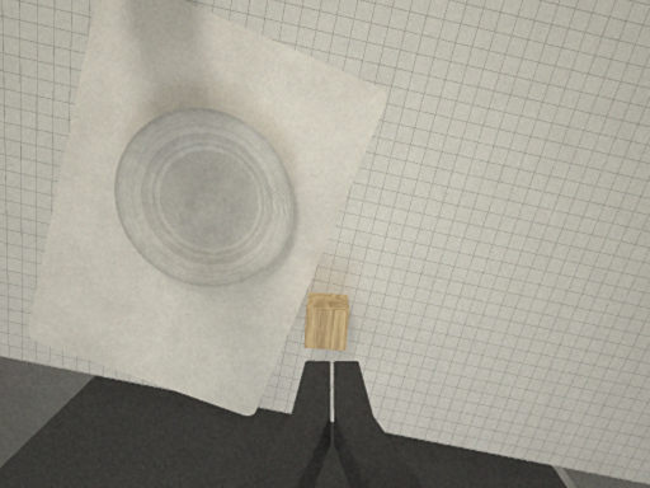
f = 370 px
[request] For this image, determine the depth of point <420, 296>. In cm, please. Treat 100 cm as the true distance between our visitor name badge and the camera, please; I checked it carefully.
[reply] approx. 43.7 cm
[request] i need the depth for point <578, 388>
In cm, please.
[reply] approx. 46.5 cm
